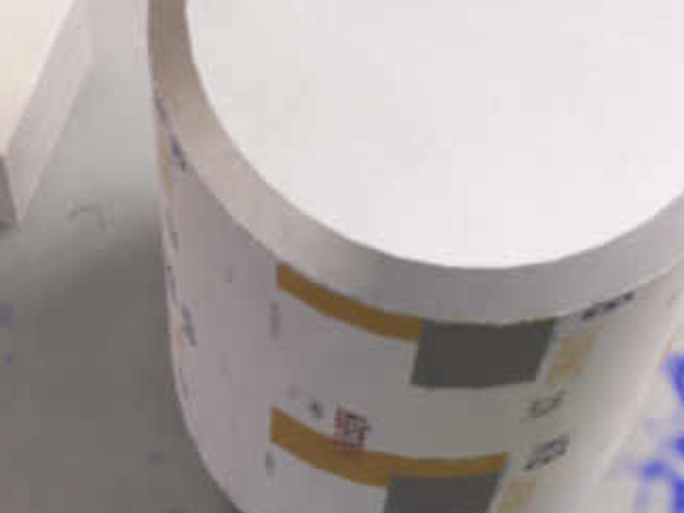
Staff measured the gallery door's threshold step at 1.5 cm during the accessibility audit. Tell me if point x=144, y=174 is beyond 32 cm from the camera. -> yes
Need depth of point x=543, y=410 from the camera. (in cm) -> 29 cm
